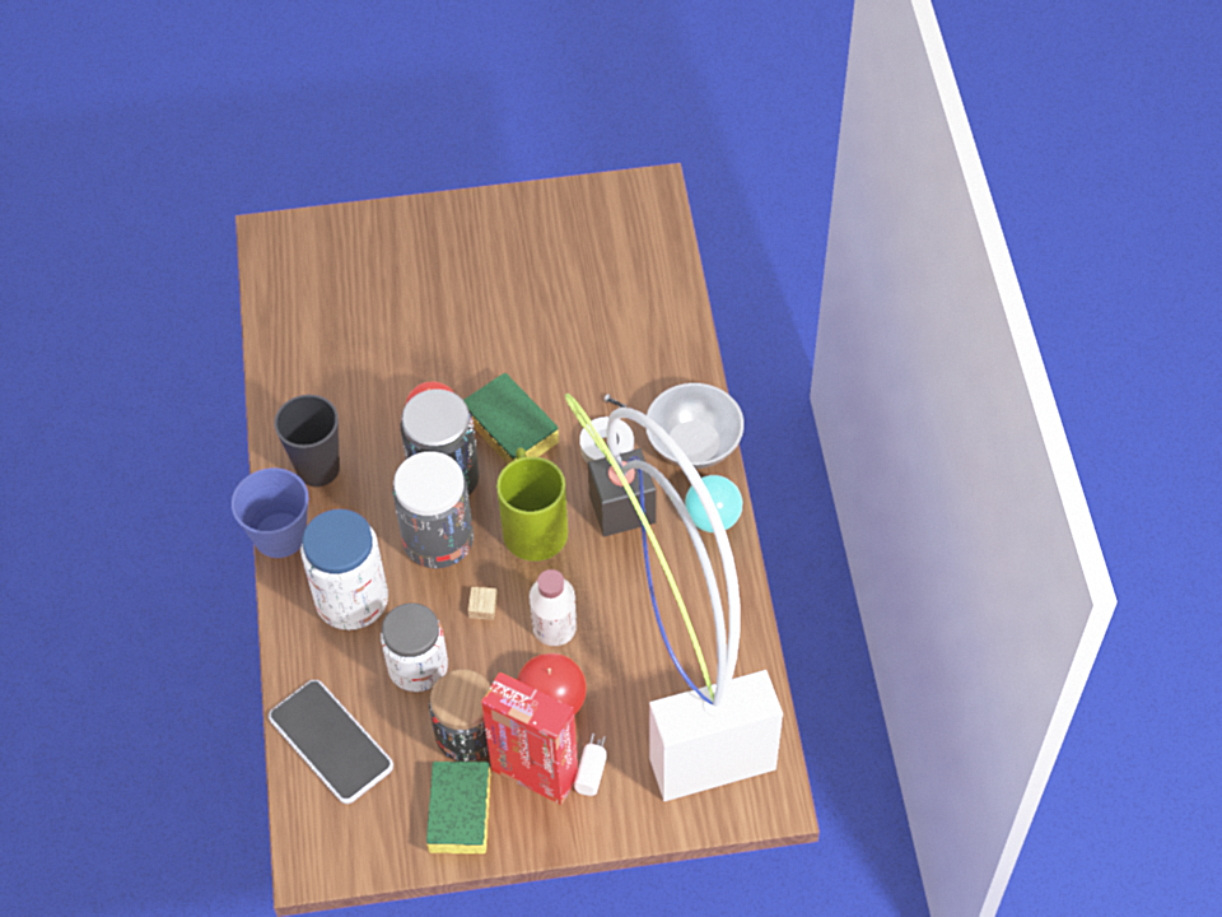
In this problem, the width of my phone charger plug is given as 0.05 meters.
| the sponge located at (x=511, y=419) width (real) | 0.08 meters |
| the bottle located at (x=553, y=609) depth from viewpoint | 2.34 meters |
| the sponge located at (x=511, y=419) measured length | 0.11 meters |
